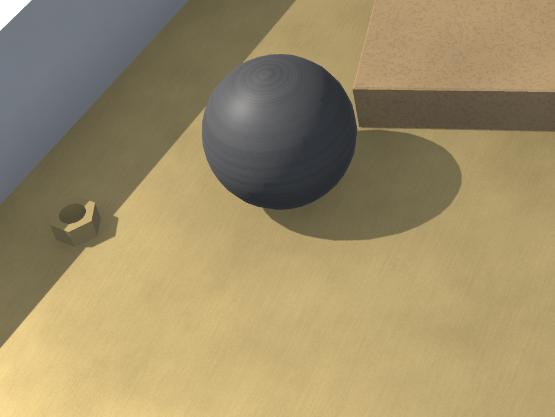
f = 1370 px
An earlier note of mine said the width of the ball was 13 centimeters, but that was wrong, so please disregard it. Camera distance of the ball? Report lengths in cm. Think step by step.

Real span ~ 6.5 cm
Opposite edges: (224, 77), (334, 187)
Span in pixels = sqrt((334 - 224)**2 + (187 - 77)**2) = 156 px
Distance = focal length * real span / span in pixels = 1370 * 6.5 / 156 = 57.1 cm
